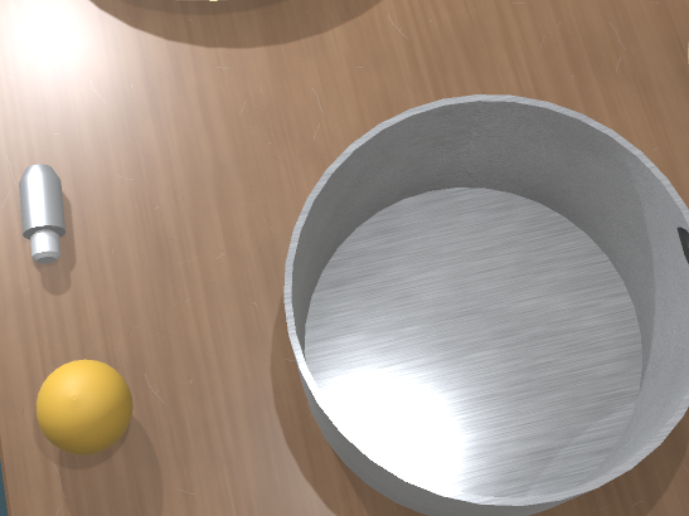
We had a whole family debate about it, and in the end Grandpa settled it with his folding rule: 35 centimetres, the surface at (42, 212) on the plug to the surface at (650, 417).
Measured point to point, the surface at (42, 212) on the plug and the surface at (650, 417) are 35 centimetres apart.
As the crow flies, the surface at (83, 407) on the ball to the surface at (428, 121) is 23 centimetres.
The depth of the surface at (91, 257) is 66 centimetres.
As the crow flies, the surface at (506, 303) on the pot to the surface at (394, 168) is 10 centimetres.
